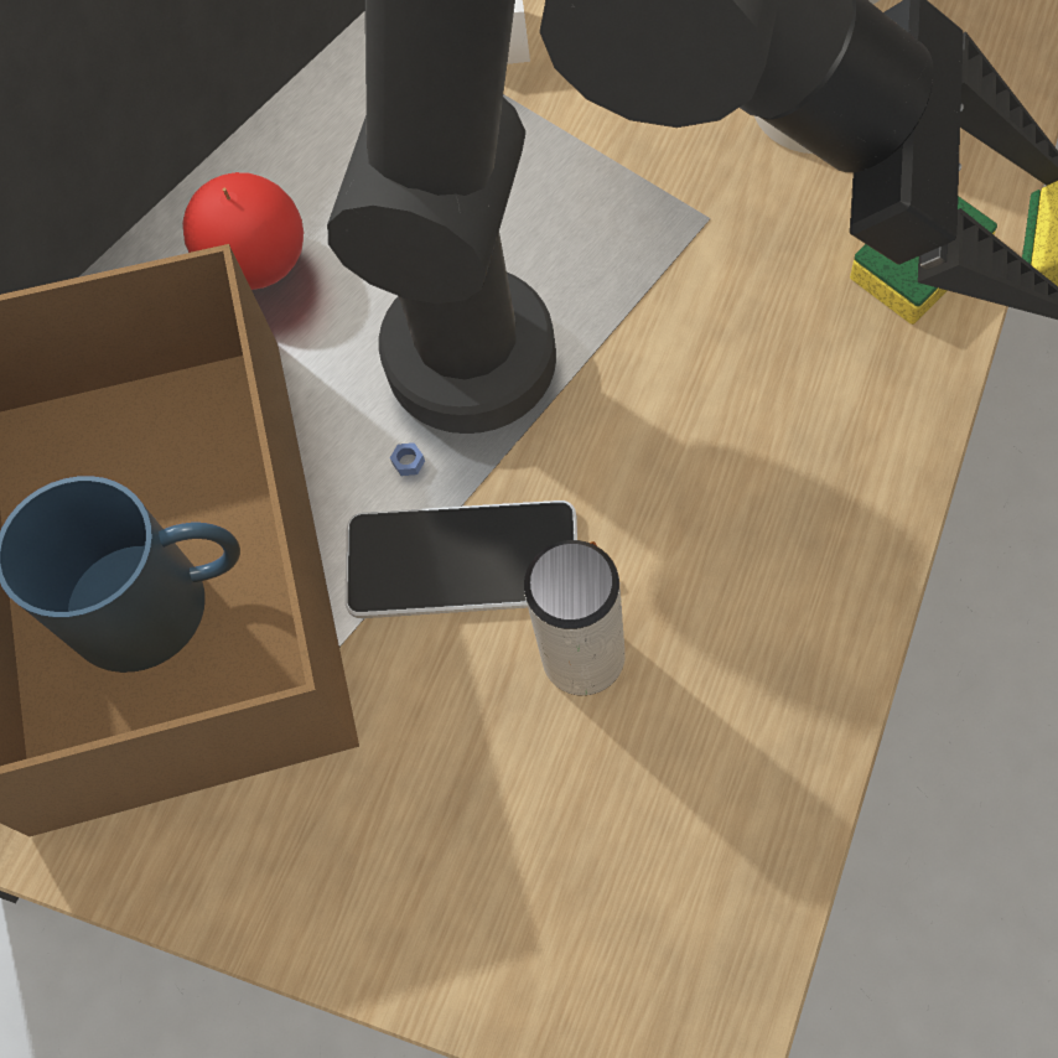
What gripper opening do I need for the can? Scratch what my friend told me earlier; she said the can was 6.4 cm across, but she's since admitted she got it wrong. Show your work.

Depth ≈ 76.4 cm
Opposite edges: (534, 628), (621, 606)
Size in pixels = √((621 − 534)² + (628 − 606)²) = 90 px
Focal length ≈ 1380 px
True size = depth × size in pixels ÷ focal length = 76.4 × 90 ÷ 1380 = 5.0 cm
